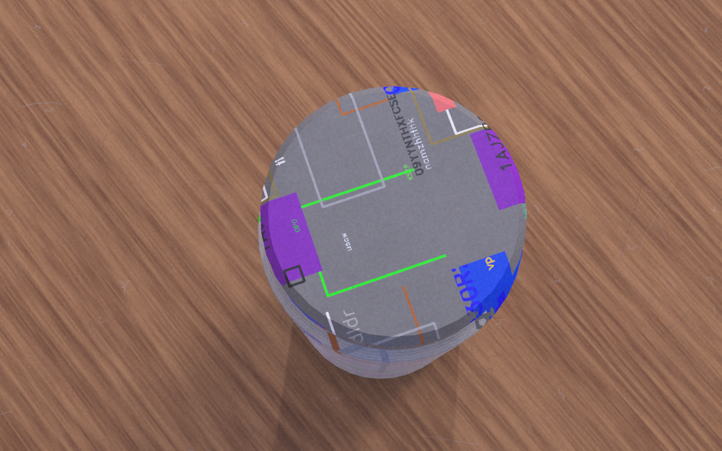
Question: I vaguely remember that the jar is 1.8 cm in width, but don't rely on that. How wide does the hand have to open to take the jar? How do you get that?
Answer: Depth ≈ 20.1 cm
Edge pixels: (278, 300), (506, 148)
Size in the image = √((506 − 278)² + (300 − 148)²) = 274 px
Focal length ≈ 860 px
True size = depth × size in the image ÷ focal length = 20.1 × 274 ÷ 860 = 6.4 cm
